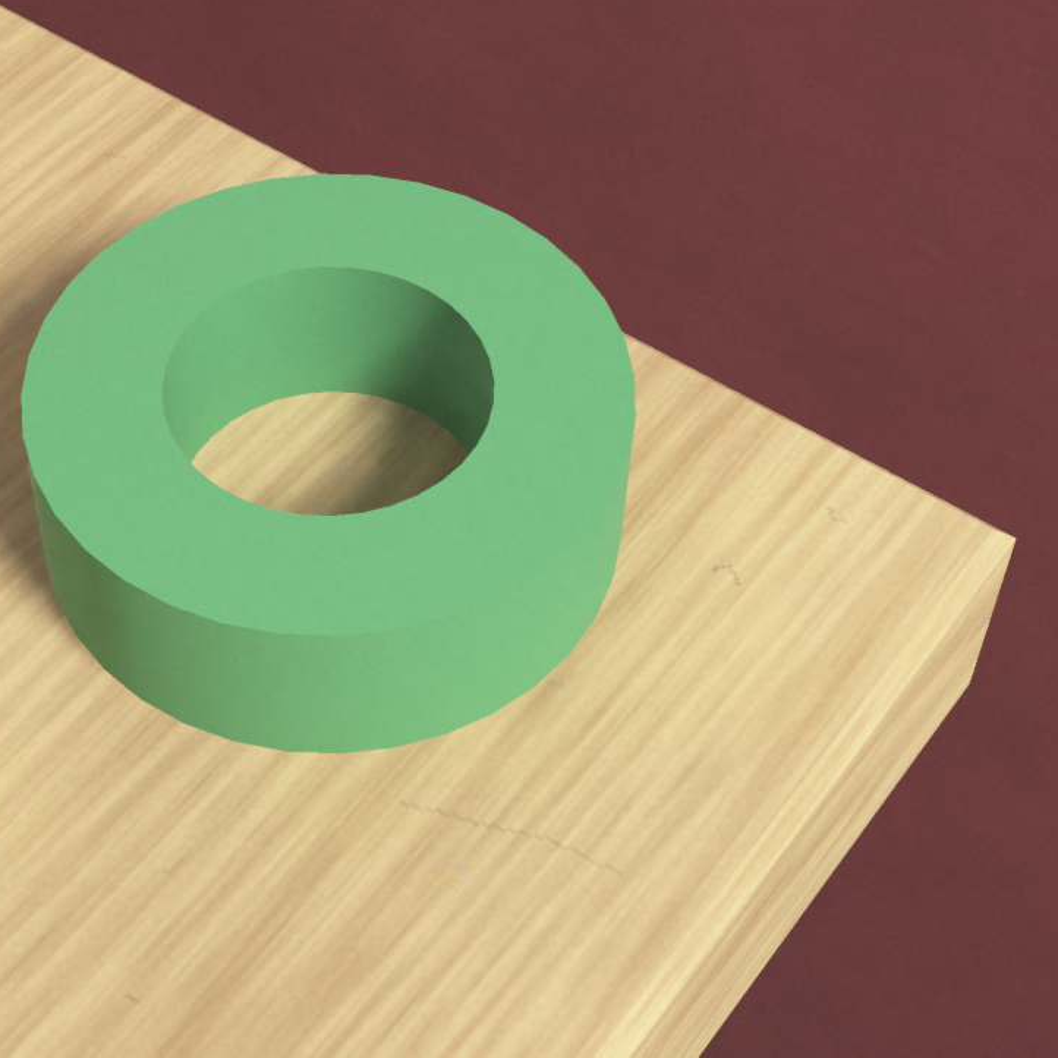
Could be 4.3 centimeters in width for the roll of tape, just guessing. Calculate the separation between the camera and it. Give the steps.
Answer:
Real size ~ 5.6 cm
Edge pixels: (28, 463), (629, 463)
Size in the image = 629 - 28 = 601 px
Focal length ~ 2400 px
Distance from the camera = focal length * real size / size in the image = 2400 * 5.6 / 601 = 22.4 cm
